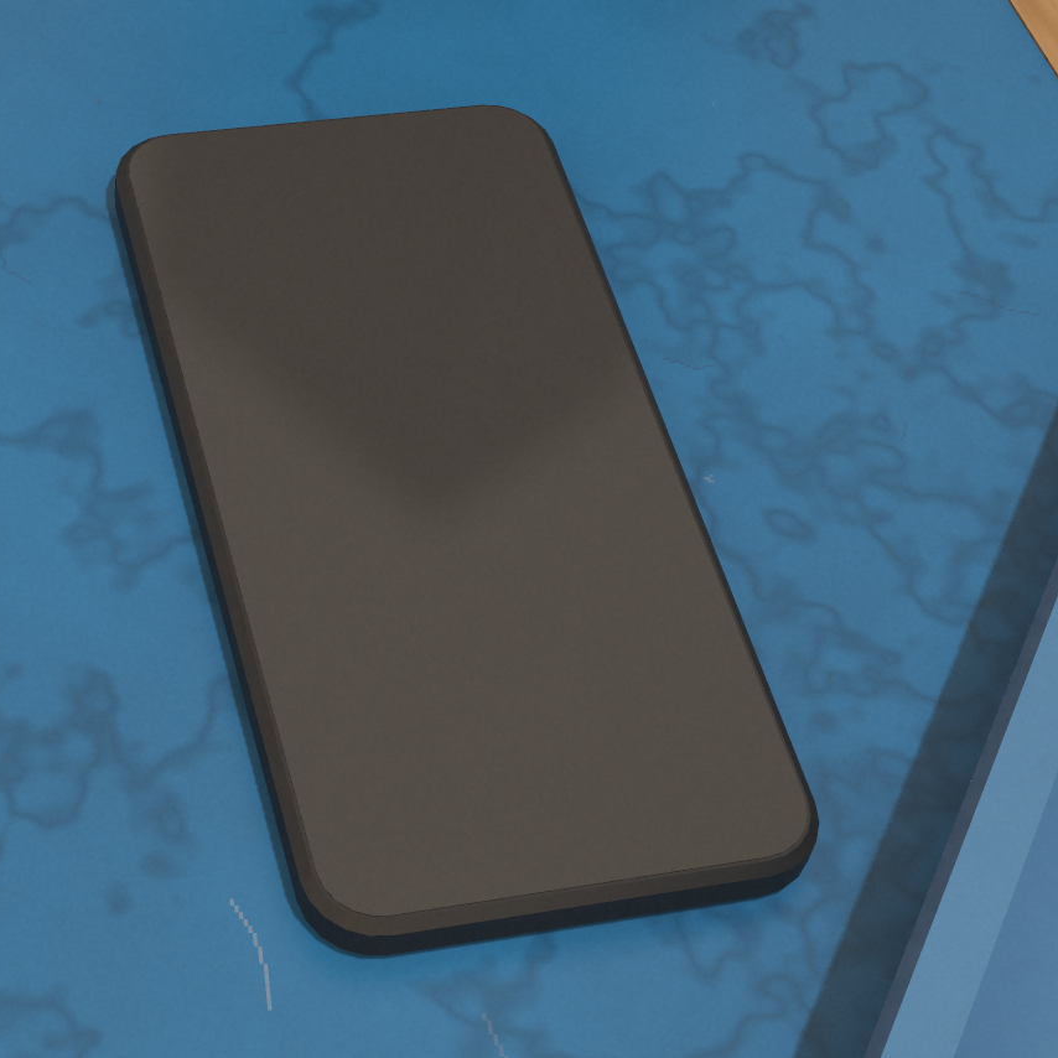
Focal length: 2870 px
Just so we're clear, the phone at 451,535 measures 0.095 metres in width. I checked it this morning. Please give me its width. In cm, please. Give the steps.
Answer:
Physical span ≈ 9.5 cm (your figure)
Answer: 9.5 cm
